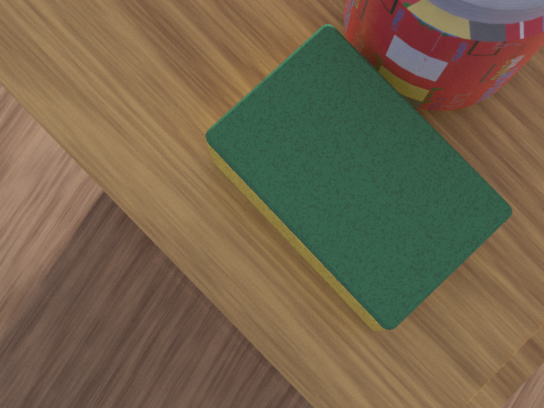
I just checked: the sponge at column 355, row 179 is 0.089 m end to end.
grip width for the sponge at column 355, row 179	0.063 m
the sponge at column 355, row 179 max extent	0.089 m
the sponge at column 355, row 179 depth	0.302 m
